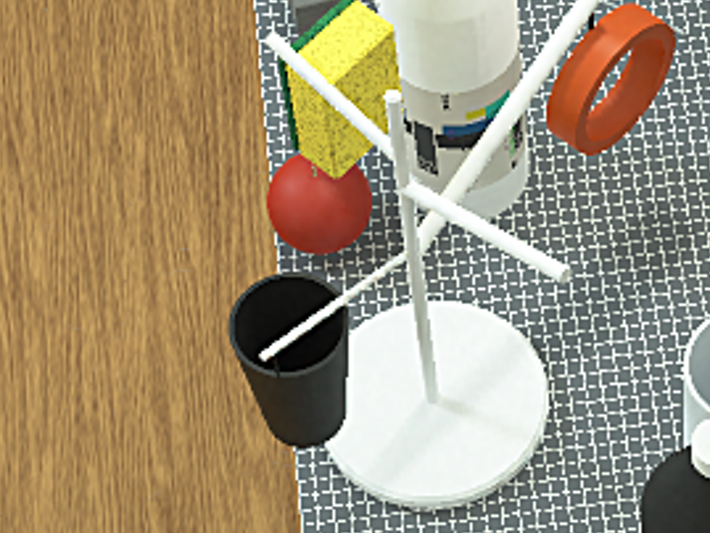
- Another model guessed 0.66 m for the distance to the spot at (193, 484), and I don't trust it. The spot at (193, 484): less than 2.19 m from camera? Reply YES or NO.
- NO
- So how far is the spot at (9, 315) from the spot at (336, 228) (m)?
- Roughly 1.17 m
